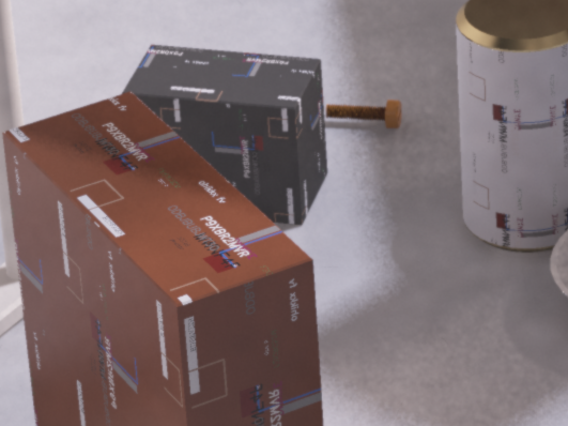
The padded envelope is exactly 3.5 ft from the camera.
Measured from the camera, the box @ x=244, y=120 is 6 ft away.
